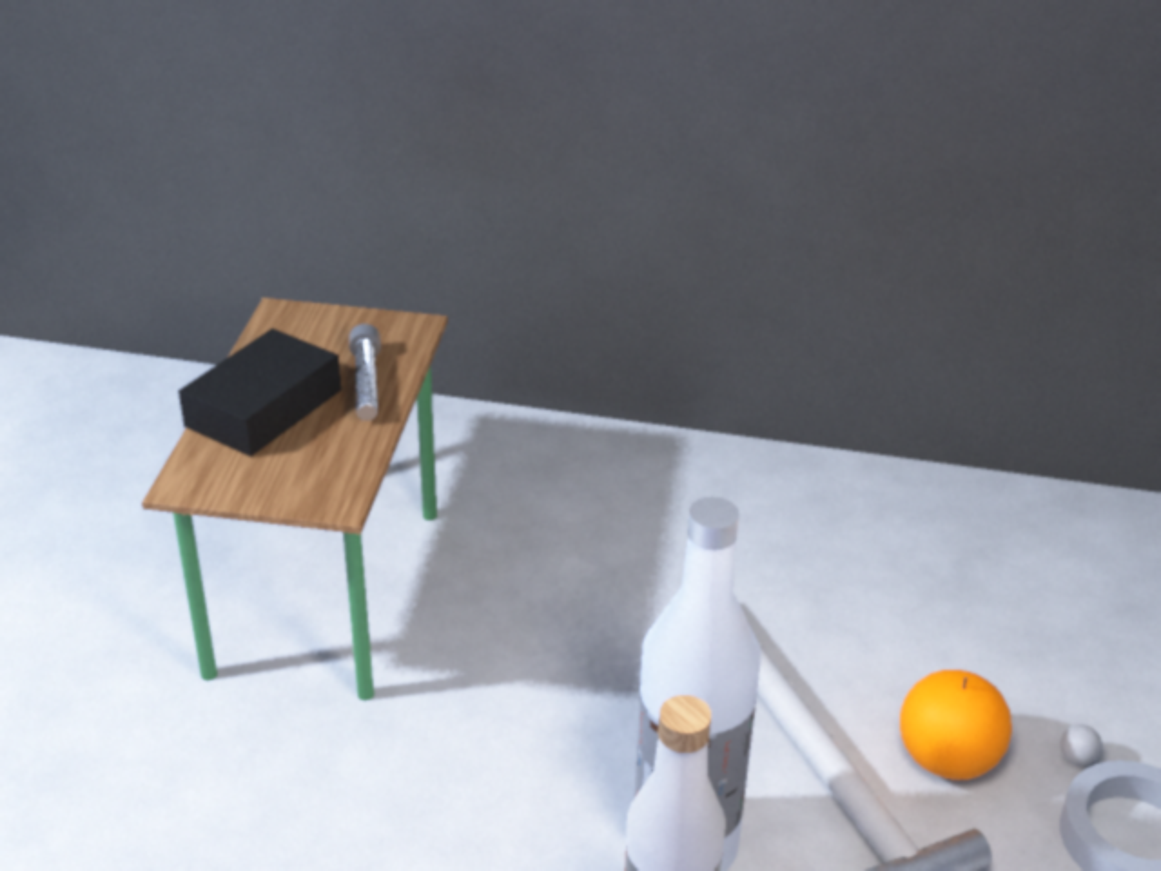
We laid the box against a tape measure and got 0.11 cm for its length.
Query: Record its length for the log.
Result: Roughly 11.2 cm. The 0.11 cm figure must have the wrong number or unit.
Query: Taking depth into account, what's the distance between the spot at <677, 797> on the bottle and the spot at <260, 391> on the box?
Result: 44.7 cm
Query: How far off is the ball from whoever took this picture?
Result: 118.3 cm
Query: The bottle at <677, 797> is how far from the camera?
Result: 94.1 cm
